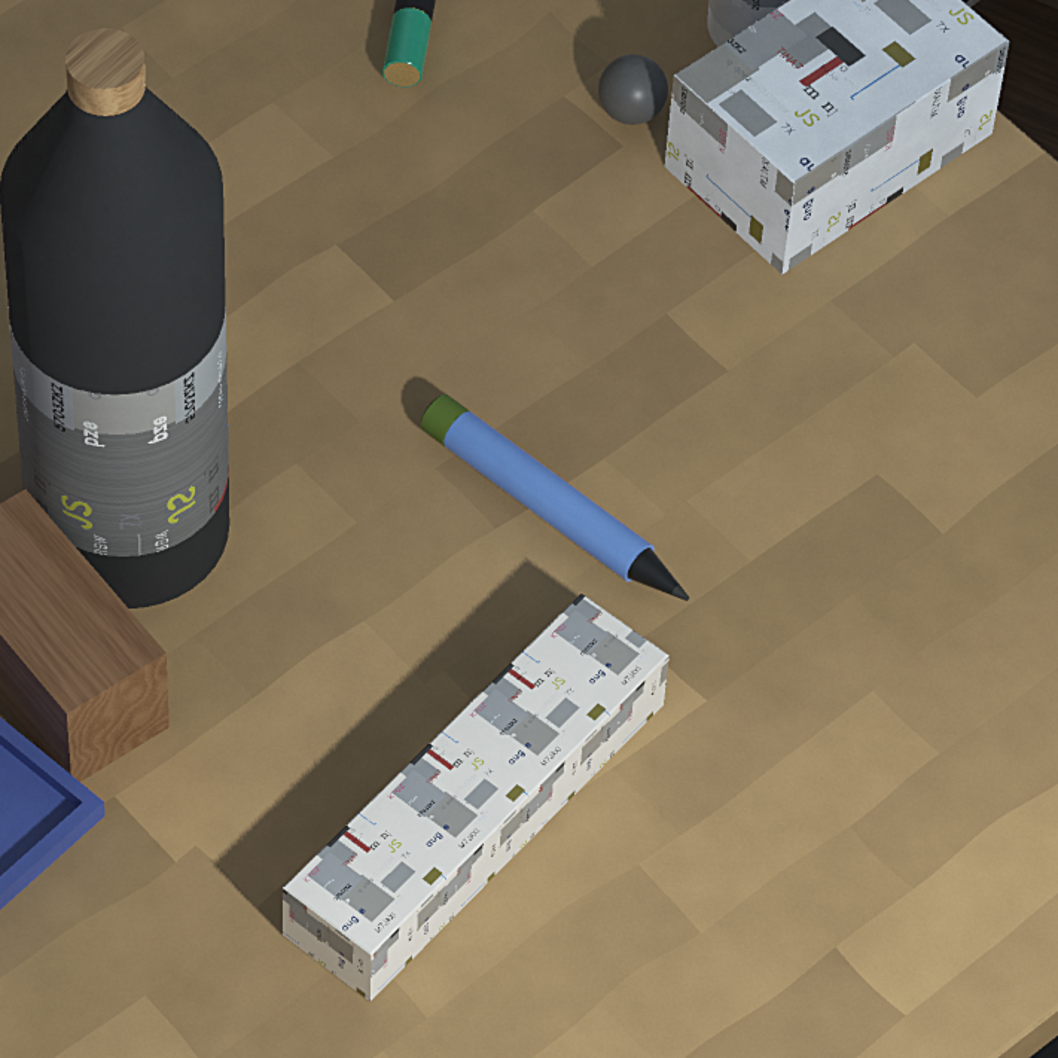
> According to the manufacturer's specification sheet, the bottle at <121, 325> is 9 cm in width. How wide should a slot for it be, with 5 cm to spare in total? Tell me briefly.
Going by the figure you gave, it's 14 cm.
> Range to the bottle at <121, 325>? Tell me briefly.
198 cm.
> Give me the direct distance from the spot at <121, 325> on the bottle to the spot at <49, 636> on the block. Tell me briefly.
16 cm
